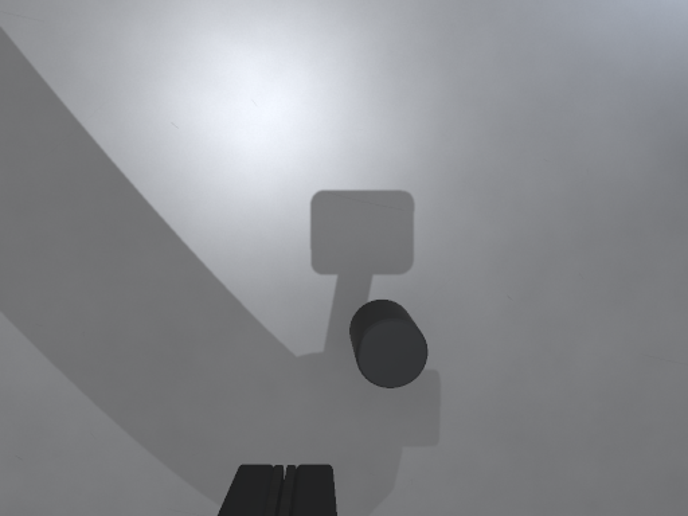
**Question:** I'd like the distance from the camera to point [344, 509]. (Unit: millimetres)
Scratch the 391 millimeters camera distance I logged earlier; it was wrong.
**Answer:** 289

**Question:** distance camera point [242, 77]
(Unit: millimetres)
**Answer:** 251

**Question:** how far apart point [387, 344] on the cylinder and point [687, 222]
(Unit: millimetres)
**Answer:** 166

